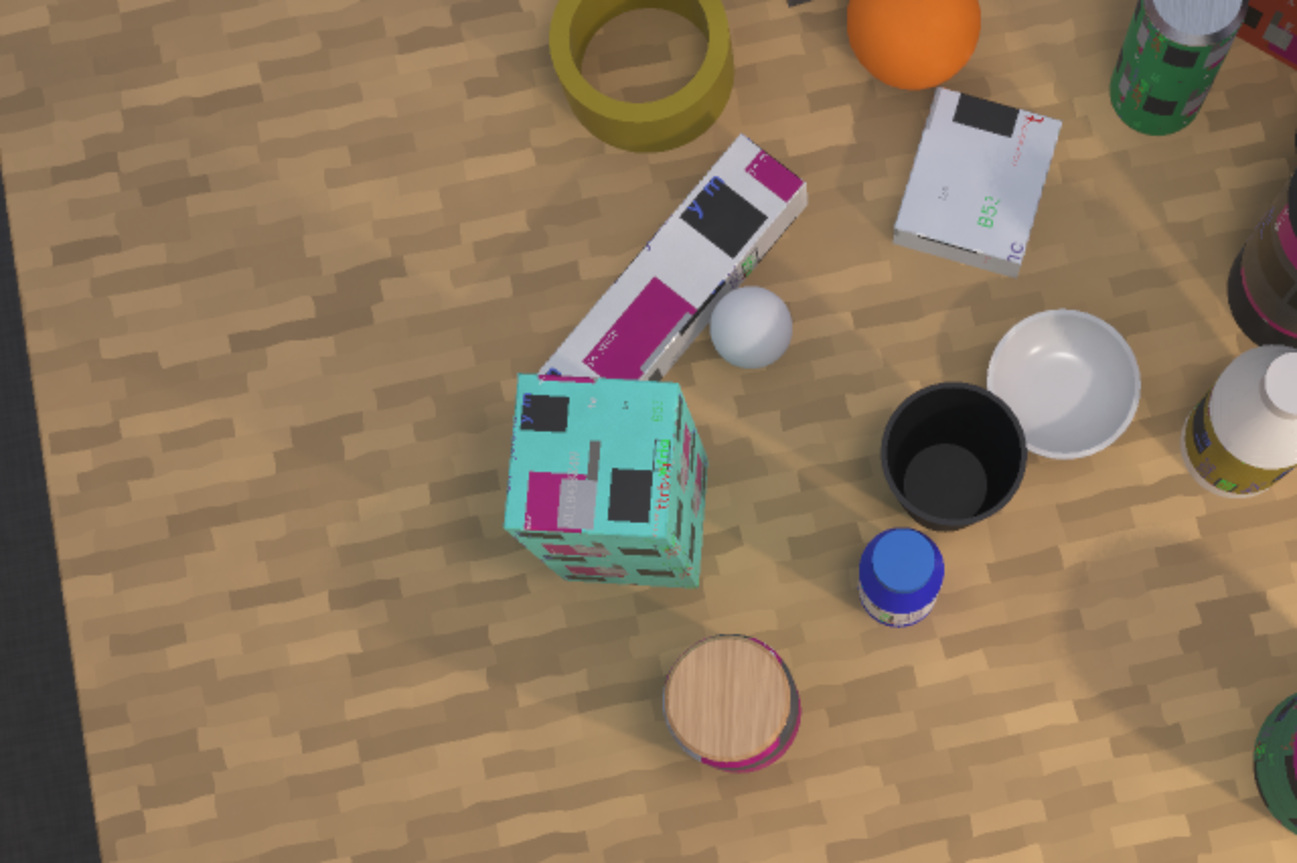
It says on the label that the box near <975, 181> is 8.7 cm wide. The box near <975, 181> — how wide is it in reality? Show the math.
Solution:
Real size: about 8.7 cm, as given
So the width is 8.7 cm.
